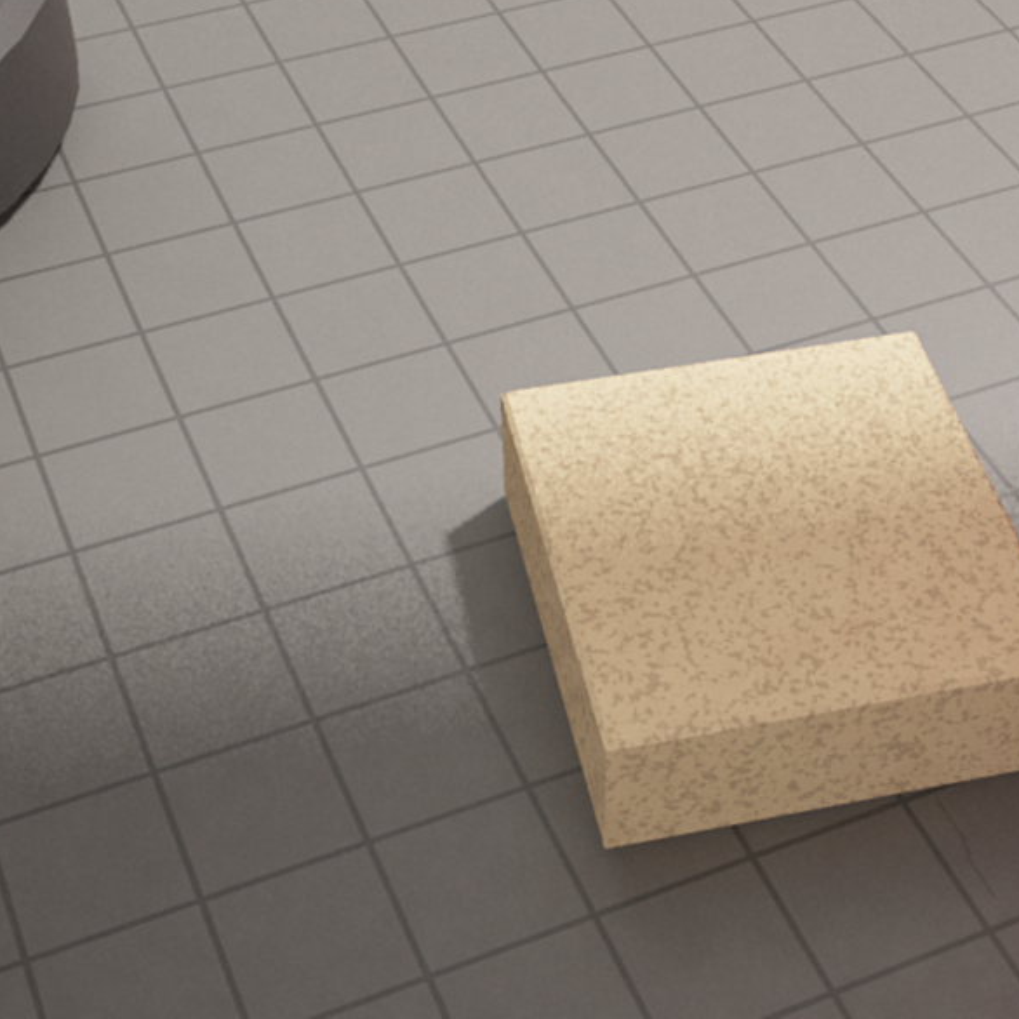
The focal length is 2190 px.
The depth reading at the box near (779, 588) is 303 mm.
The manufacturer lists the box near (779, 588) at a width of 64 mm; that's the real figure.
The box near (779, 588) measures 64 mm across.
